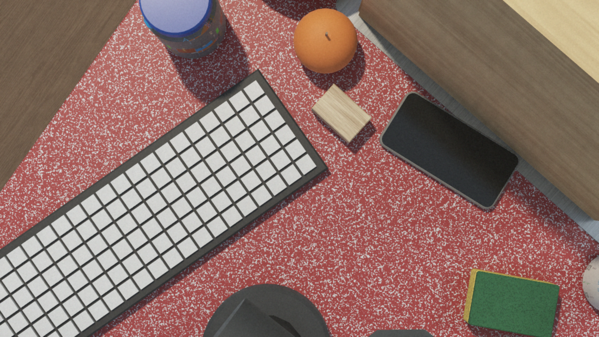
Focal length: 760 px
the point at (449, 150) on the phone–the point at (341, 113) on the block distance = 12.3 centimeters
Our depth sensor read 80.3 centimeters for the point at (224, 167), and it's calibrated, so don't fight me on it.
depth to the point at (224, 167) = 80.3 centimeters
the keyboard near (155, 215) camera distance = 80.2 centimeters
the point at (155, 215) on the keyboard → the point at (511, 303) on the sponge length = 38.2 centimeters
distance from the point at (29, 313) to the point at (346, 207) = 35.1 centimeters
